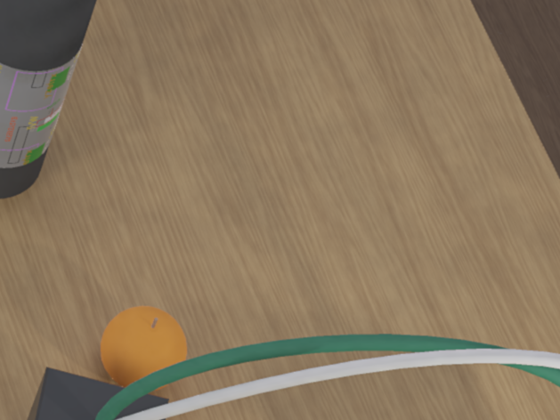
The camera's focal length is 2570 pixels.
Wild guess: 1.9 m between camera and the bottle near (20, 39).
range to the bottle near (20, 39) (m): 1.82
